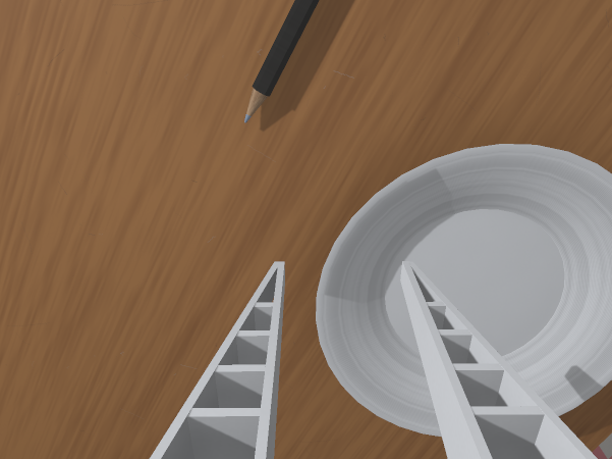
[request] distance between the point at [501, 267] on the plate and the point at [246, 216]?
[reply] It's about 0.122 m.
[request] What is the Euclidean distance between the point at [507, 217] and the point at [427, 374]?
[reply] About 0.13 m apart.
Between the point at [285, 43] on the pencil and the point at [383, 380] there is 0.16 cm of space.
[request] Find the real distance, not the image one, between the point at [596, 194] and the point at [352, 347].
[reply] Approximately 0.125 m.
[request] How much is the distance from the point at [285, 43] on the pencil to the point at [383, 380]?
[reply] It looks closer to 0.164 m, so I'd double-check that 0.16 cm.
